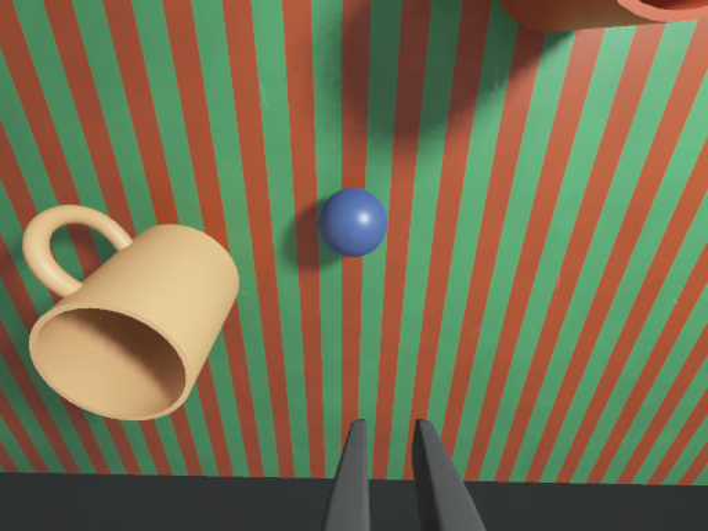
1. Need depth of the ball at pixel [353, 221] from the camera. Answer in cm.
Around 20.6 centimeters.
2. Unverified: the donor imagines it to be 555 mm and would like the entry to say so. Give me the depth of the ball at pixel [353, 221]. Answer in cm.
Around 20.6 centimeters.
